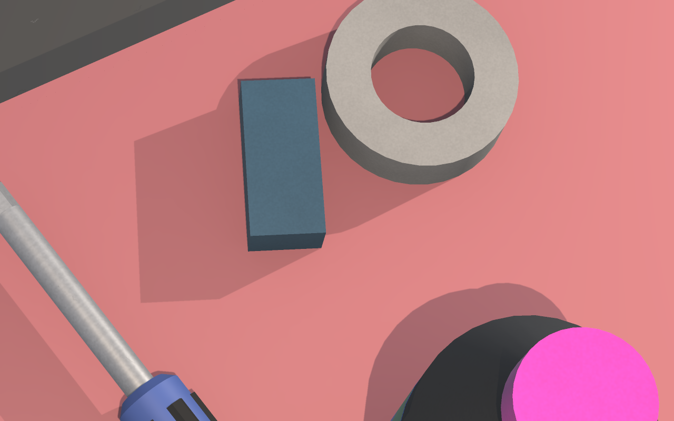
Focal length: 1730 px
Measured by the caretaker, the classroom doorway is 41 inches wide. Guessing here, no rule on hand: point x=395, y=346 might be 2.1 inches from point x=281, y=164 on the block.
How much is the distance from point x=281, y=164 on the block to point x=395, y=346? 2.5 inches
